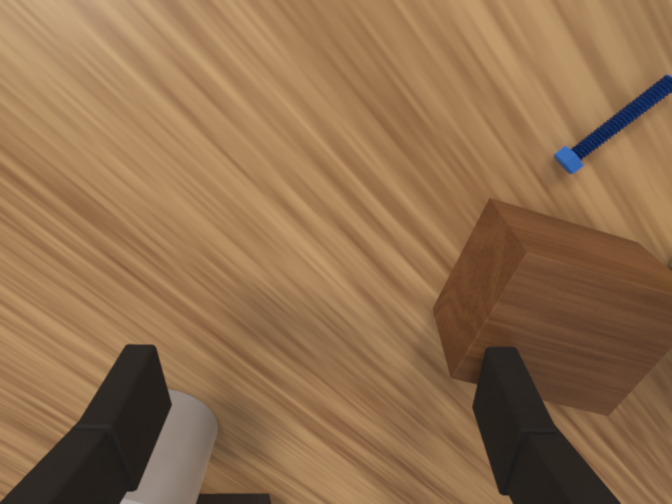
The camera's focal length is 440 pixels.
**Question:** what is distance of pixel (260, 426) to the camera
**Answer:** about 7.8 inches

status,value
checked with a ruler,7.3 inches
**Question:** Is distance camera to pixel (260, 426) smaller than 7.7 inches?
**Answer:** yes

